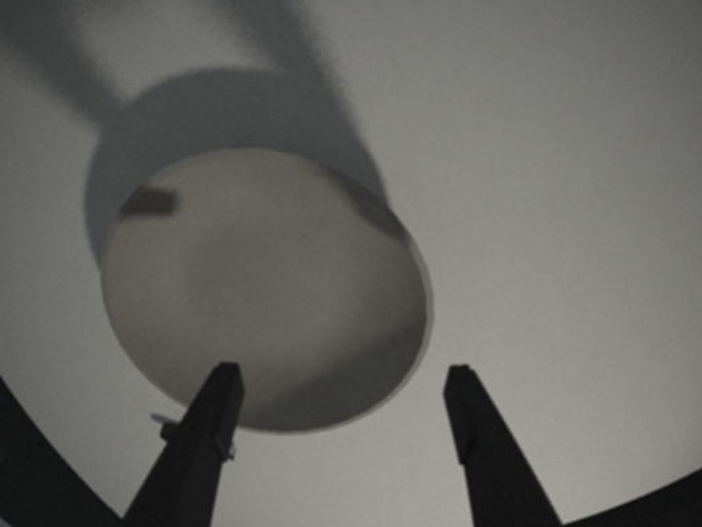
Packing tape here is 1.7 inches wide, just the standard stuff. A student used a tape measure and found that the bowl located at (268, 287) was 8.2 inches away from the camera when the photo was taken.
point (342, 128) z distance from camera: 6.9 inches
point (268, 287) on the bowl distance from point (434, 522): 13.7 inches
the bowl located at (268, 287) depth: 8.2 inches
